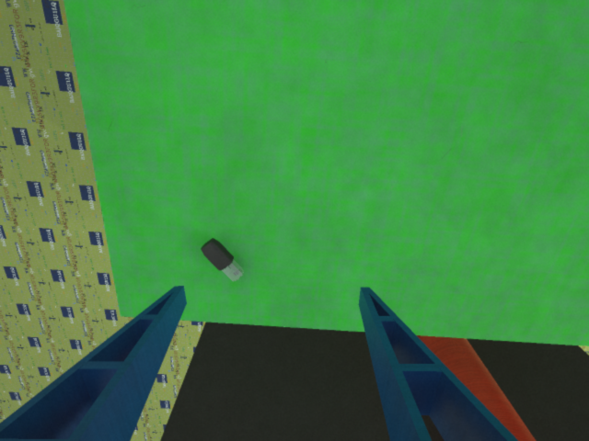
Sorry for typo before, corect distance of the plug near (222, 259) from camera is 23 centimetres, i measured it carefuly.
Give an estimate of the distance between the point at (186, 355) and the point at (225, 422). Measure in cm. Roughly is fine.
Around 79 centimetres

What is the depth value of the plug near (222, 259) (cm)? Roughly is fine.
23 centimetres

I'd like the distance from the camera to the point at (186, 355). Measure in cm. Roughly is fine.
Around 114 centimetres

